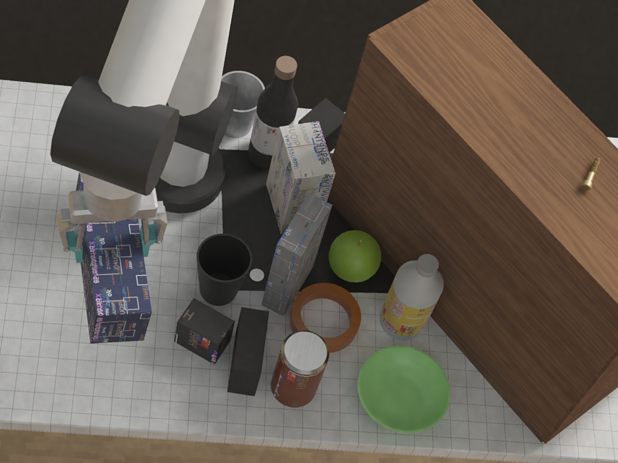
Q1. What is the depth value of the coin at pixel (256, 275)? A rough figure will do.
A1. 2 m

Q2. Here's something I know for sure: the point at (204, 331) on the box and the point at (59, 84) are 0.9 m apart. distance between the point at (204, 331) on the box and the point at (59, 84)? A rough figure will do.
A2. 0.9 m

